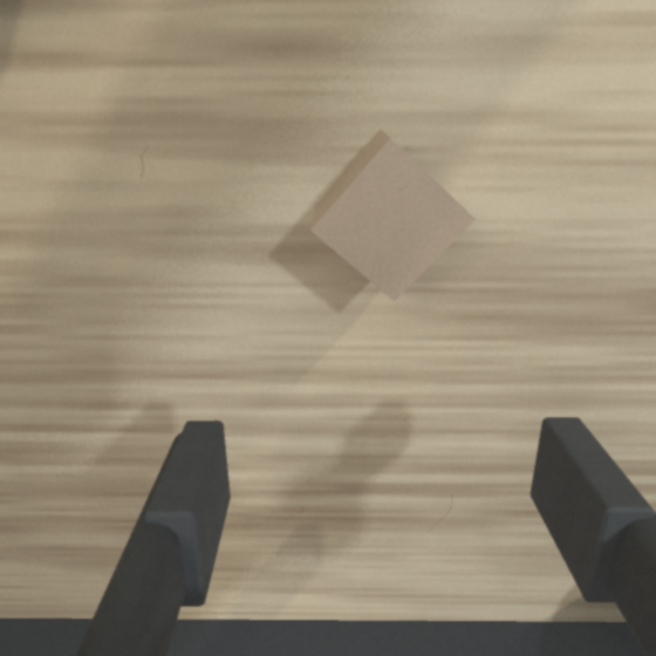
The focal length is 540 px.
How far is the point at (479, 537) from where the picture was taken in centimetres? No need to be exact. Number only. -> 18
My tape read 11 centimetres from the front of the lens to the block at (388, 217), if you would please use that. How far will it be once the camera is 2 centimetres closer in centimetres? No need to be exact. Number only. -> 9
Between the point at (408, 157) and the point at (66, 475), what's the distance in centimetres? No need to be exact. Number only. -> 14
